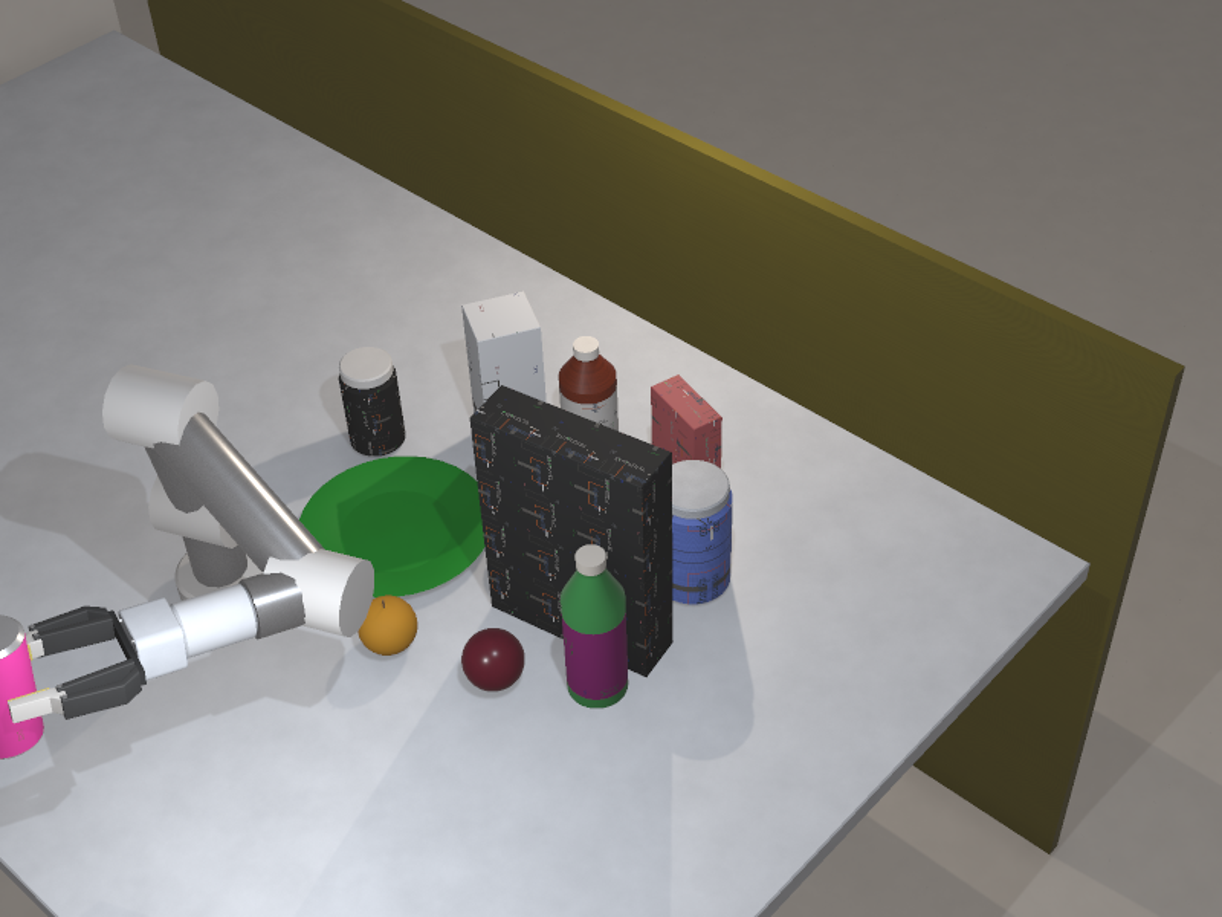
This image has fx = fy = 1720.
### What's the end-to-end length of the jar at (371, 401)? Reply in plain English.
It comes to about 0.13m.

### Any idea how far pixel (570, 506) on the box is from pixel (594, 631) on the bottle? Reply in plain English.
My estimate is 0.13m.

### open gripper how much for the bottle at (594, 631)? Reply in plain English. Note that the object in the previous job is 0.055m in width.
I'd say 0.06m.

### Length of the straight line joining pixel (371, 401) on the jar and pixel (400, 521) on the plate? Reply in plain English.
roughly 0.15m

